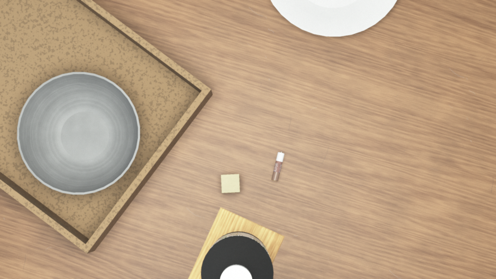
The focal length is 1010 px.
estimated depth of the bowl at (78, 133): 1.55 meters
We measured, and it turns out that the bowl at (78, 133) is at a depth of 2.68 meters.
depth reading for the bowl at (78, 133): 2.68 meters
